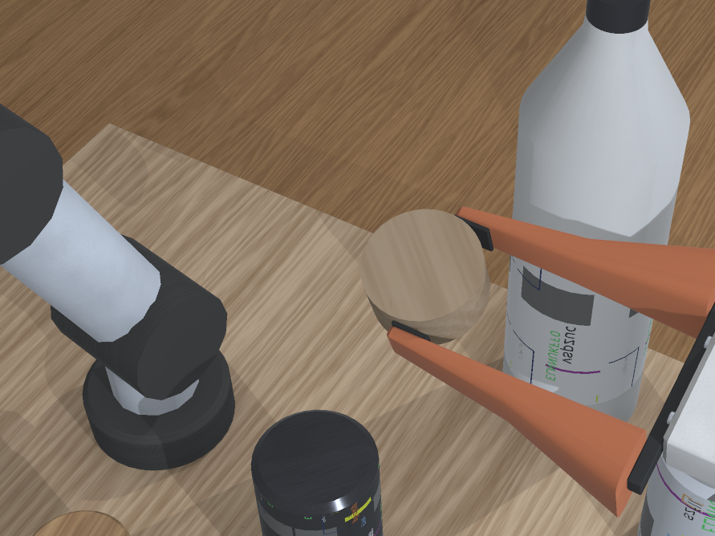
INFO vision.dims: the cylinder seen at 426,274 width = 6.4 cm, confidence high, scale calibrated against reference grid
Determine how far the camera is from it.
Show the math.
Real span = 6.4 cm (given)
Edges: (366, 294), (485, 260)
Apparent span = √((485 - 366)² + (294 - 260)²) = 124 px
Focal length ≈ 1350 px
Distance = focal length × real span / apparent span = 1350 × 6.4 / 124 = 69.7 cm
